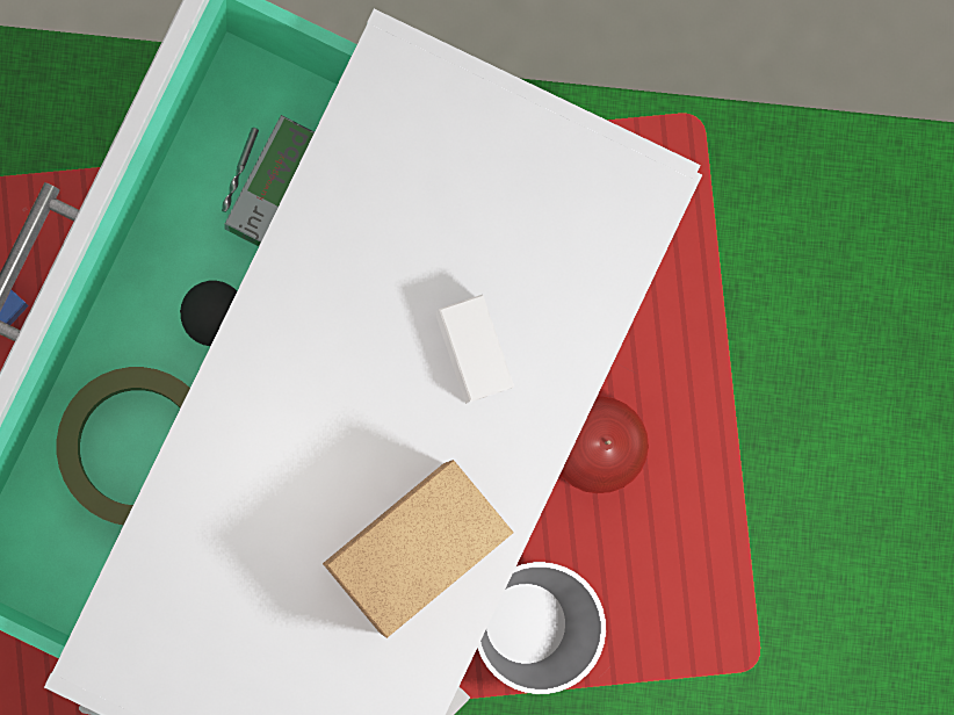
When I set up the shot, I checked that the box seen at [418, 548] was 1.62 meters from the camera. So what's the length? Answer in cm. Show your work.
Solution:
Distance ≈ 162.0 cm (given)
Endpoints: (354, 600), (482, 495)
Size in the image = √((482 − 354)² + (600 − 495)²) = 166 px
Focal length ≈ 2160 px
True size = distance × size in the image ÷ focal length = 162.0 × 166 ÷ 2160 = 12.4 cm
